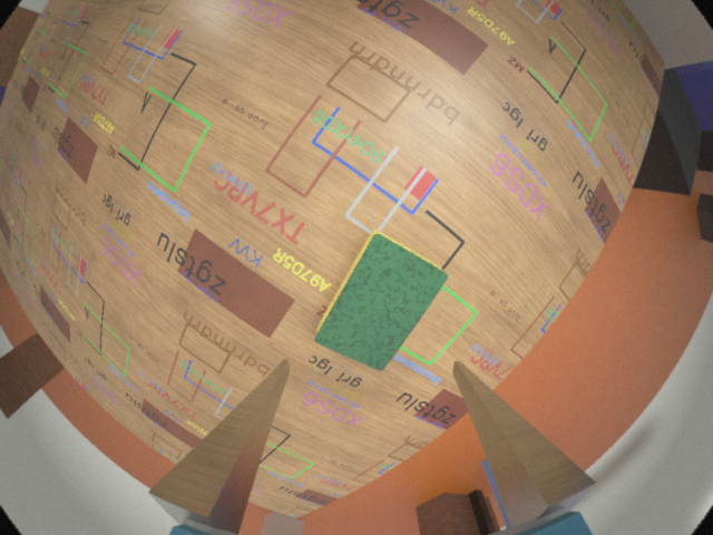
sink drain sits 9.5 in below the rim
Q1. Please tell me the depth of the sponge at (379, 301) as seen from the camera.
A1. 7.9 in

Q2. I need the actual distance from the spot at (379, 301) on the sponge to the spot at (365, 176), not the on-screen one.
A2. 3.9 in

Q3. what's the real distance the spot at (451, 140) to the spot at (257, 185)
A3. 6.5 in

